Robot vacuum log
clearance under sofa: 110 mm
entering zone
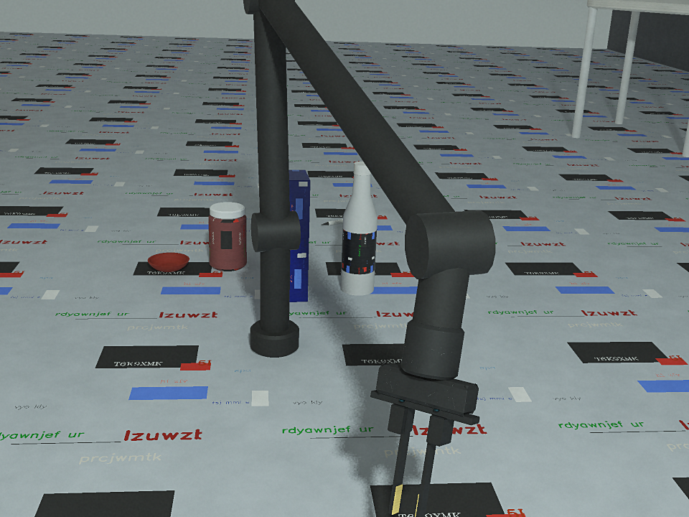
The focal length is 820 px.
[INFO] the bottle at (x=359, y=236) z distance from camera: 1404 mm
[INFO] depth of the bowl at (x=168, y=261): 1550 mm
